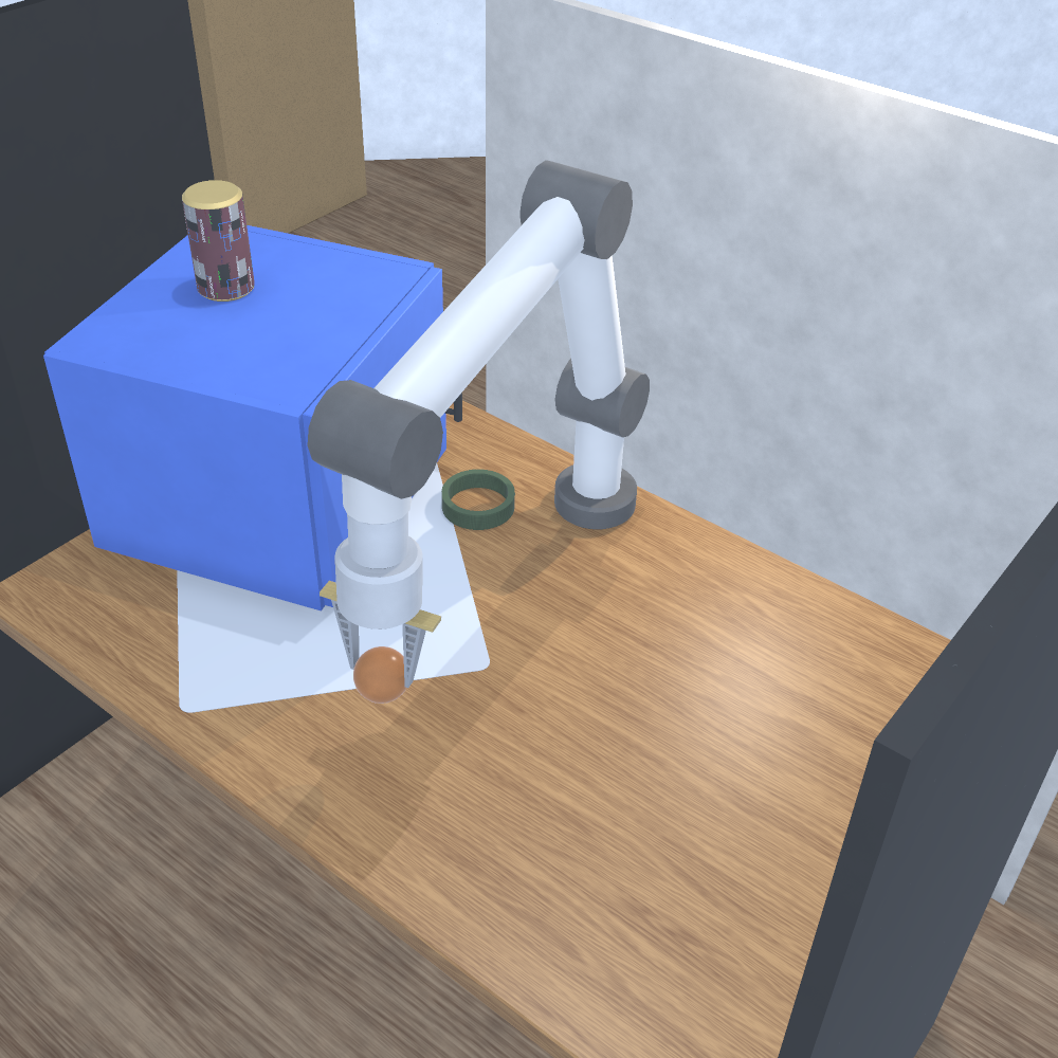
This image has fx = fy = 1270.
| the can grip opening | 0.2 ft. |
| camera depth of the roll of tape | 5.2 ft. |
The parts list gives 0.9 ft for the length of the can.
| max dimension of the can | 0.9 ft. |
